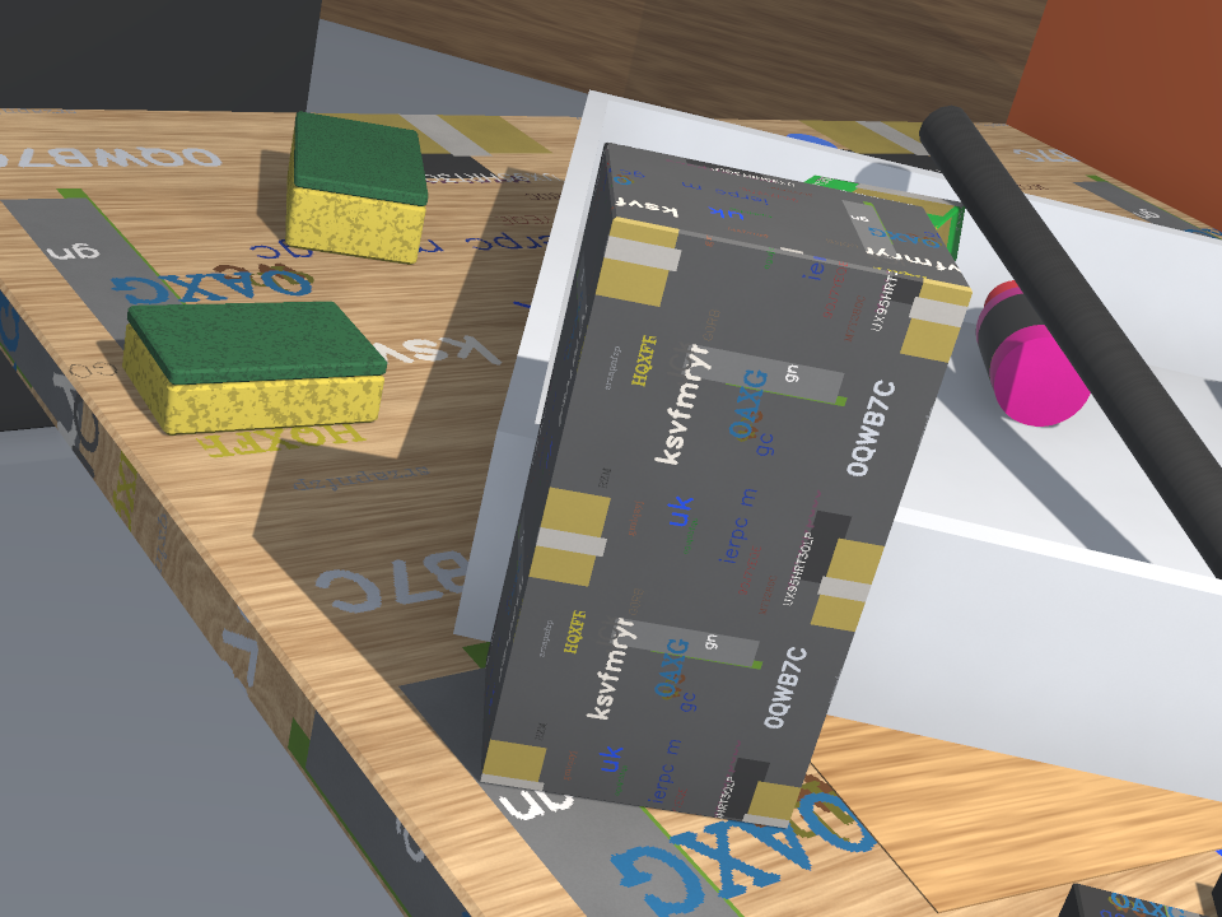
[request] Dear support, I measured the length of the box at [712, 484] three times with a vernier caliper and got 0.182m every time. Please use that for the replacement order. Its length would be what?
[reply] 0.182m.
